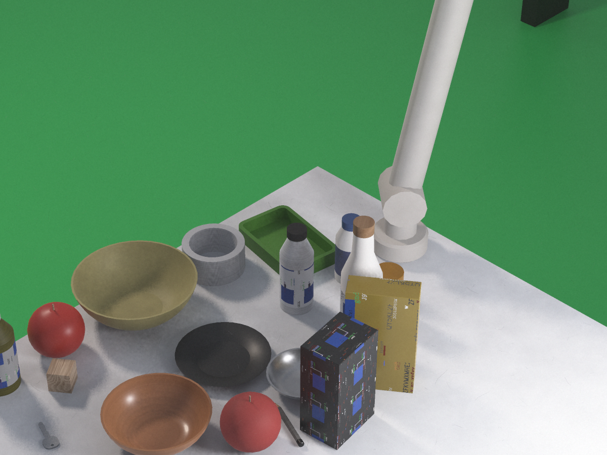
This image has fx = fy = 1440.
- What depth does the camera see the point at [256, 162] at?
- 4.01 metres
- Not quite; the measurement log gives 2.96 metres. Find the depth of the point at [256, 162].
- 2.96 metres
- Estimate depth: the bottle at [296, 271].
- 1.59 metres
